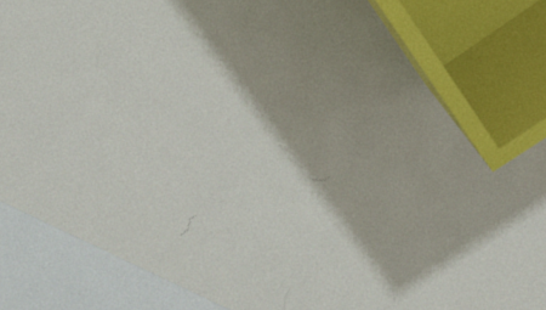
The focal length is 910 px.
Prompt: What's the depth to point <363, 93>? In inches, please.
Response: The distance between the lens and point <363, 93> is 6.9 inches.

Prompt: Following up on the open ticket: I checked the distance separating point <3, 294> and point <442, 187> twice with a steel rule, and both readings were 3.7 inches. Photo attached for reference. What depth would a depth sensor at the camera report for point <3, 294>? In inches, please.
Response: The camera is separated from point <3, 294> by 7.5 inches.

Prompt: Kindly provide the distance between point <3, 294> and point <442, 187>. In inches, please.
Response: A string stretched from point <3, 294> to point <442, 187> would measure 3.7 inches.

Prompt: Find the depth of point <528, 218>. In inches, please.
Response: The camera is separated from point <528, 218> by 7.4 inches.

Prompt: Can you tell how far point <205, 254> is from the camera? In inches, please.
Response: The depth of point <205, 254> is 7.4 inches.

